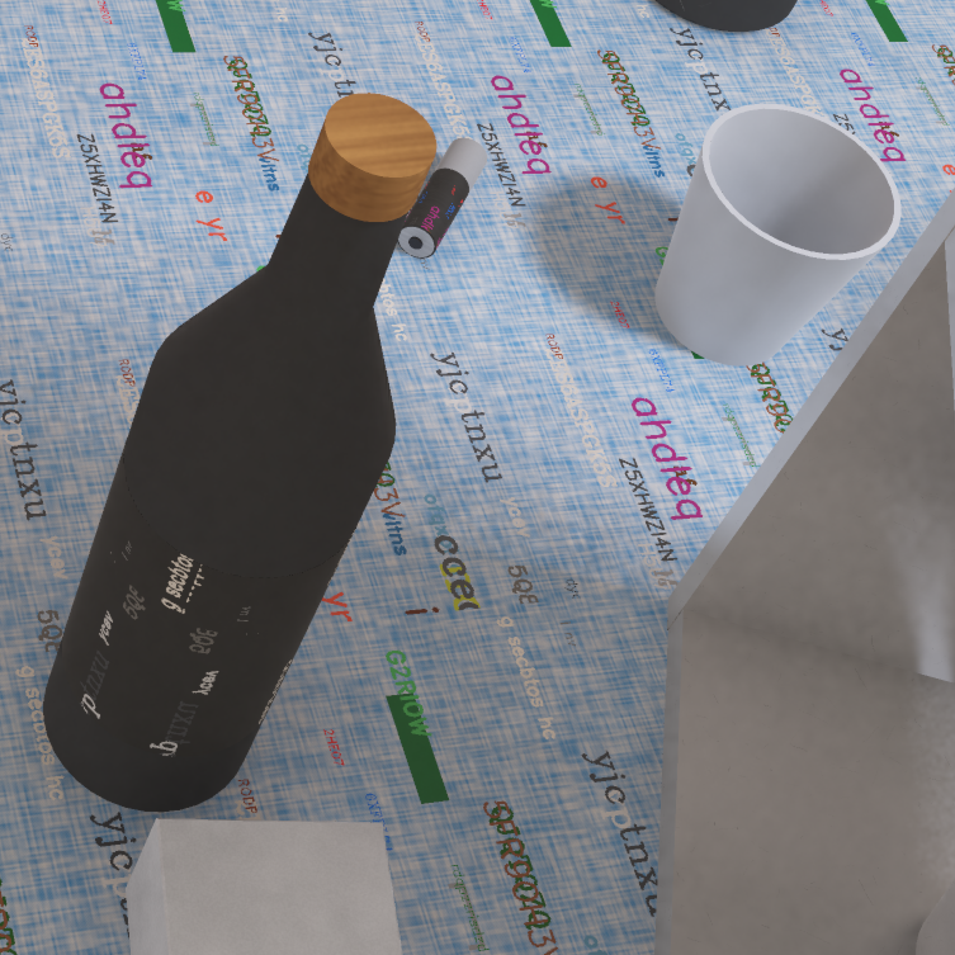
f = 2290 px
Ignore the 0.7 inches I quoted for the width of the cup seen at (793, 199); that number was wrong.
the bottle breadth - 2.9 inches.
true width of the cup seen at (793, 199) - 3.1 inches.
